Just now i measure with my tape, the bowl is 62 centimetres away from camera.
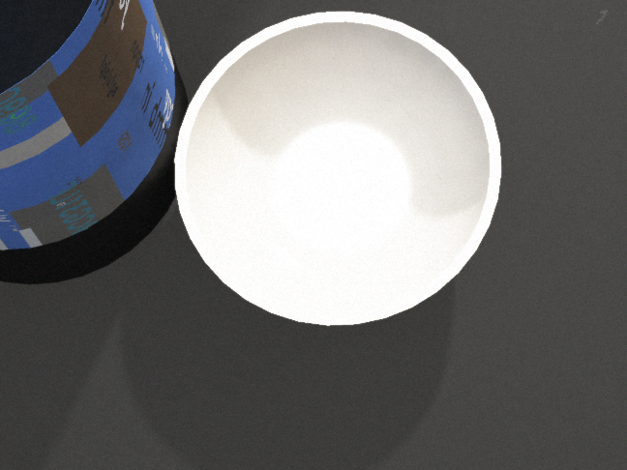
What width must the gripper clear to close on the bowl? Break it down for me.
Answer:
Distance ≈ 62.0 cm (your figure)
Opposite edges: (175, 168), (500, 168)
Size in the image = 500 − 175 = 325 px
Focal length ≈ 2250 px
Physical size = distance × size in the image ÷ focal length = 62.0 × 325 ÷ 2250 = 9.0 cm
